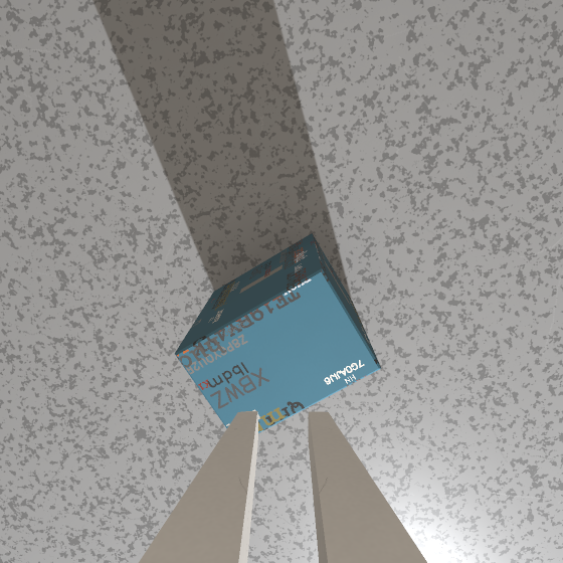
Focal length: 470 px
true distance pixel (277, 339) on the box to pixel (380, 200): 0.11m
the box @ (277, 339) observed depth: 0.17m
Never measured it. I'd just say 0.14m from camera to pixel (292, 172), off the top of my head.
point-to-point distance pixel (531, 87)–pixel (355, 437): 0.21m
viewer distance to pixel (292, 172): 0.24m
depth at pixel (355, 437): 0.28m
